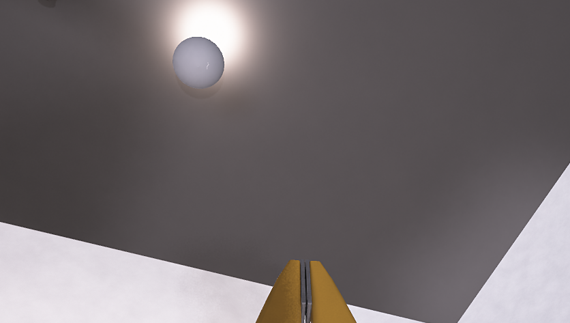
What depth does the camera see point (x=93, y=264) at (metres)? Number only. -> 0.733
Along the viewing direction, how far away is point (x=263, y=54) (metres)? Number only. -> 0.303
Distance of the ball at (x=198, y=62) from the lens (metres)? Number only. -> 0.259
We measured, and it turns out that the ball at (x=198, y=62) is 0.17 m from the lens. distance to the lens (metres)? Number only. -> 0.17
